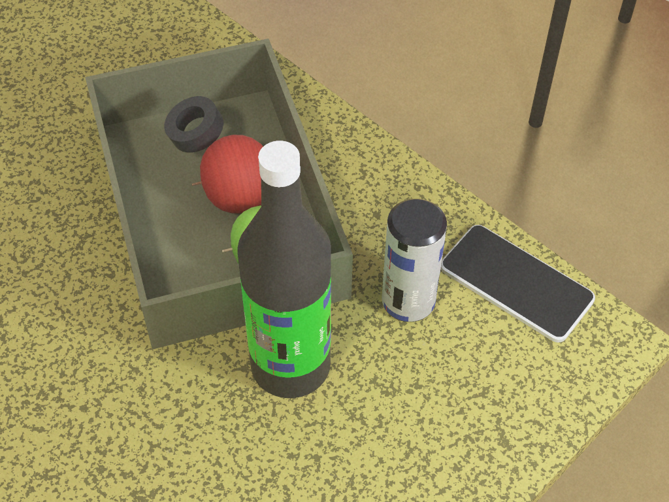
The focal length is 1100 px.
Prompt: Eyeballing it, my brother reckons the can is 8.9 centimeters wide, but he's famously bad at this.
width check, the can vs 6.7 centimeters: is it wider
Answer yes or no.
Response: No

